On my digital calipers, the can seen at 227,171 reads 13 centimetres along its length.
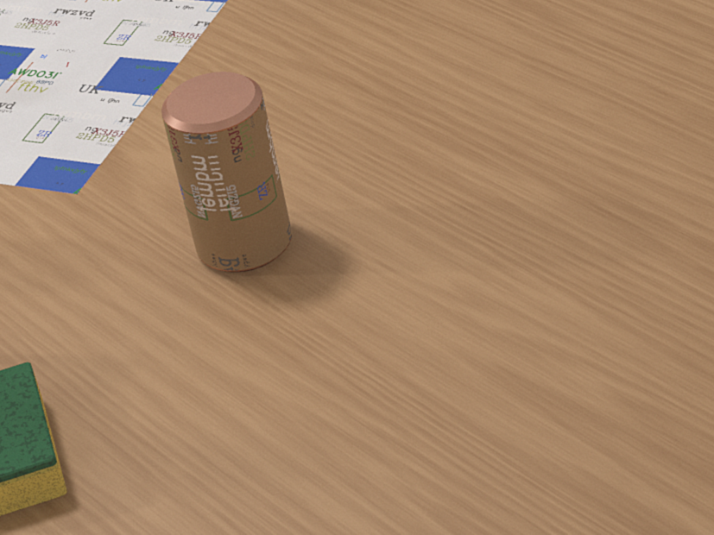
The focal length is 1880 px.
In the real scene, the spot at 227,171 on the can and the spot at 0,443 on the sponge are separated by 22 centimetres, point to point.
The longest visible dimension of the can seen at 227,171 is 13 centimetres.
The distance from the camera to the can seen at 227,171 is 116.5 centimetres.
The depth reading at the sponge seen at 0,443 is 108.1 centimetres.
